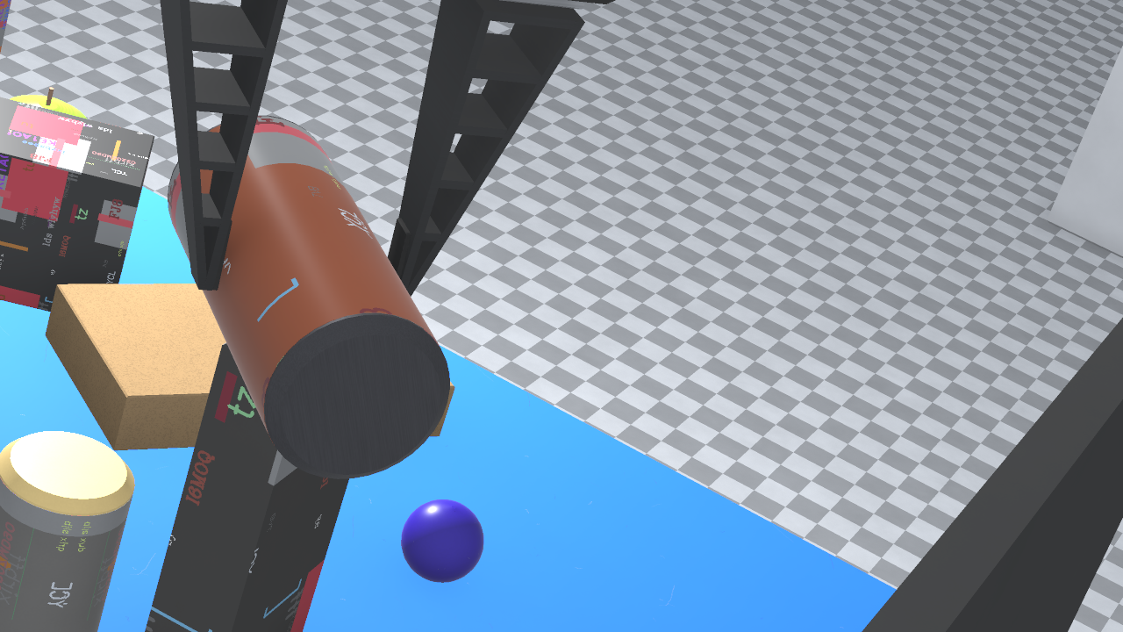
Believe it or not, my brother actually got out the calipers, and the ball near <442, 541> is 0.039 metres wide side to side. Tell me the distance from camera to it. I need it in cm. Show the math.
Physical size ≈ 3.9 cm (your figure)
Endpoints: (401, 541), (482, 541)
Apparent size = 482 - 401 = 81 px
Focal length ≈ 2530 px
Distance from the camera = focal length * physical size / apparent size = 2530 * 3.9 / 81 = 121.8 cm
